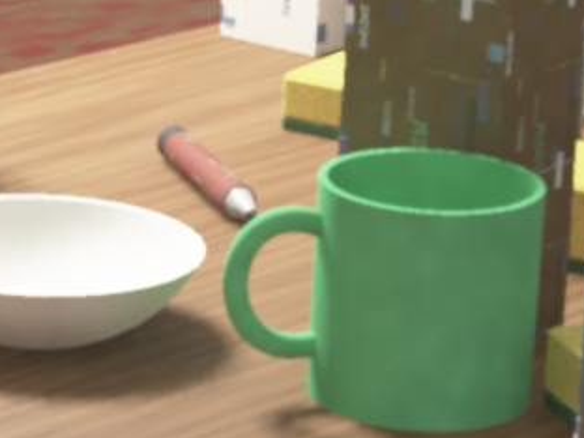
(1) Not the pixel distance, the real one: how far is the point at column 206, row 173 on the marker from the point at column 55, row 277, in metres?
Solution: 0.15
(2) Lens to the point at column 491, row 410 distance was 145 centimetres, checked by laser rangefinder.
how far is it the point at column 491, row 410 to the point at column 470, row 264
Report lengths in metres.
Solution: 0.06
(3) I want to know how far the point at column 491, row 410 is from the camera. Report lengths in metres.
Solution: 1.45
